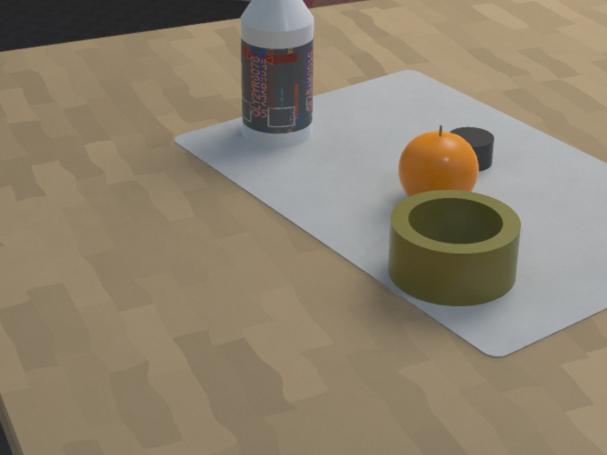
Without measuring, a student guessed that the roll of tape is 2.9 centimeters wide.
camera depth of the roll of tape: 99.1 centimeters.
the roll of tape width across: 10 centimeters.
